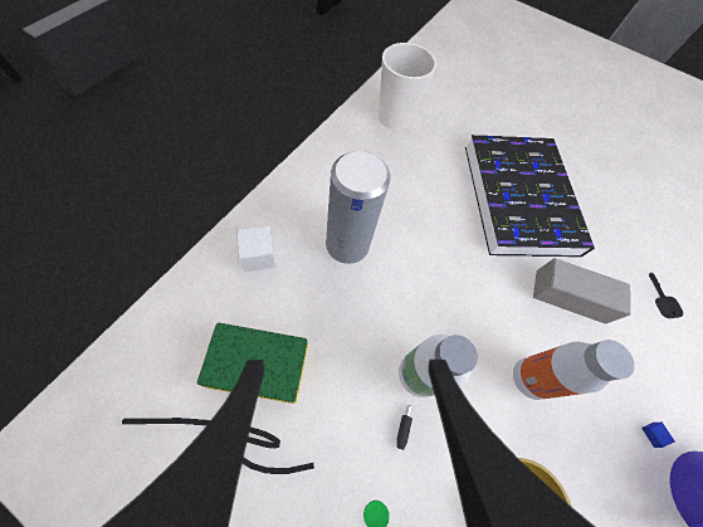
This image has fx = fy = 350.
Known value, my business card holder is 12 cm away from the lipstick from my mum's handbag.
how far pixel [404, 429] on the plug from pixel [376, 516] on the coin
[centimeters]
7.6
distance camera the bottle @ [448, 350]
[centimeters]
27.1
